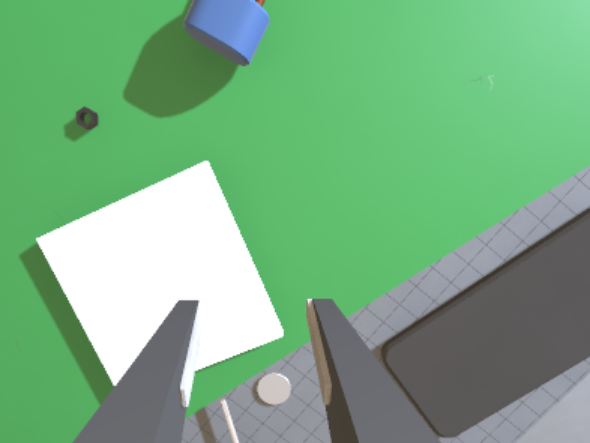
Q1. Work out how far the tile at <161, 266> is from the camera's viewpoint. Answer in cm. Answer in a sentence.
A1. Along the camera's viewing axis, the tile at <161, 266> is 22.4 centimeters out.

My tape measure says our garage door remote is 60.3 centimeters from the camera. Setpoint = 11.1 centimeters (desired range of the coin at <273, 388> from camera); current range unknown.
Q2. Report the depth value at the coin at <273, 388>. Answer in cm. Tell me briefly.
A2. The coin at <273, 388> is at a depth of 23.9 centimeters.

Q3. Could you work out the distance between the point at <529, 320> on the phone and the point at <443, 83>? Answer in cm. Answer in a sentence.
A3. Between the point at <529, 320> on the phone and the point at <443, 83>, the distance is 13.2 centimeters.

